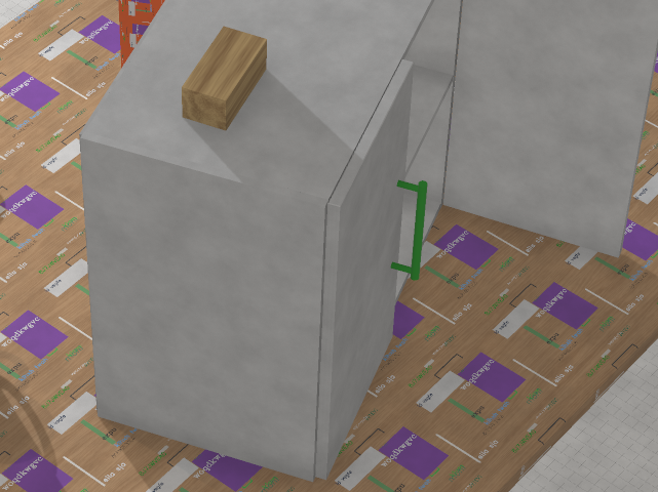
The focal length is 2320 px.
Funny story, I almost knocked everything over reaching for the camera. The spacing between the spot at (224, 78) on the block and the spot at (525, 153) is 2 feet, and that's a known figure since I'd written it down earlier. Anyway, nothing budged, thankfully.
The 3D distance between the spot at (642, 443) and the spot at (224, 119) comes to 5 feet.
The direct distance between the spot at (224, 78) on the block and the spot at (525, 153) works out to 2 feet.
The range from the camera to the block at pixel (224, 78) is 8 feet.
